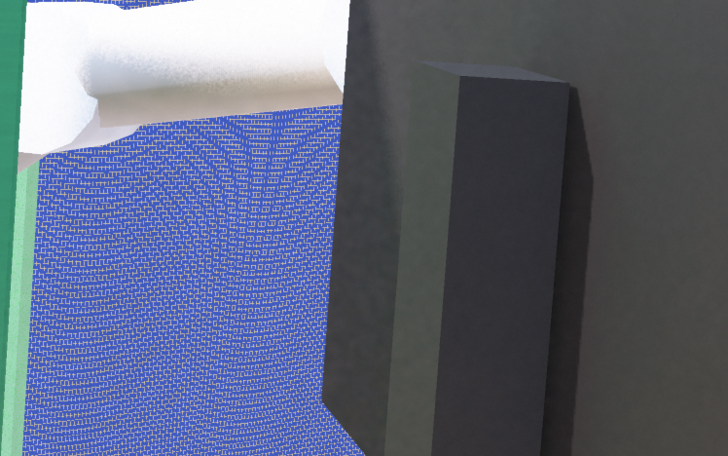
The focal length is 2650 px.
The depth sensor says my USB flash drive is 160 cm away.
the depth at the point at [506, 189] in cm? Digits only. 58.8
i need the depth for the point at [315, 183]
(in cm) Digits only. 504
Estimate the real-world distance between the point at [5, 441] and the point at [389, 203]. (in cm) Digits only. 266.4
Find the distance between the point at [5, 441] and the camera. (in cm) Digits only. 340.8
